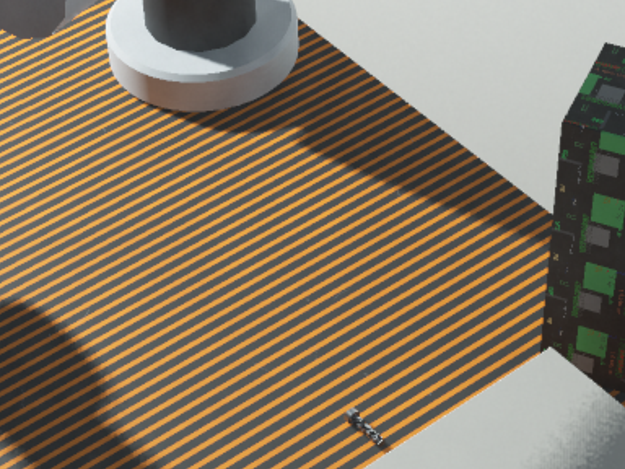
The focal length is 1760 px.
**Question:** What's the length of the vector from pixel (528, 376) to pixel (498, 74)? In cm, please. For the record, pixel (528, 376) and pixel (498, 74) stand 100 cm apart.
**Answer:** 100 cm

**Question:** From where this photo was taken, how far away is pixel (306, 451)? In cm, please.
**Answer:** 129.3 cm

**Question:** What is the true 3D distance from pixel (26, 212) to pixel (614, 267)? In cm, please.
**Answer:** 51.8 cm

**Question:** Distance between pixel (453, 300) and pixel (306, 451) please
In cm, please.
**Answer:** 19 cm

